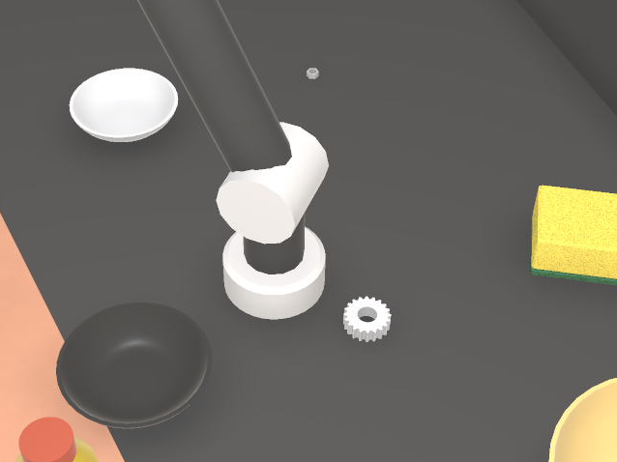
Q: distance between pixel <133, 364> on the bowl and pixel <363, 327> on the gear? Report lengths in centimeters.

16 cm.

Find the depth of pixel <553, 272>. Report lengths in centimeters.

84 cm.

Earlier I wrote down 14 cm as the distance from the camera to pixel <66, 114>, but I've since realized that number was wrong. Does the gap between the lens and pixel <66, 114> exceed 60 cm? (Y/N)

Y.

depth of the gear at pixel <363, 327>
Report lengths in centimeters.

80 cm.

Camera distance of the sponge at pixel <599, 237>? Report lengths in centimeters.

82 cm.

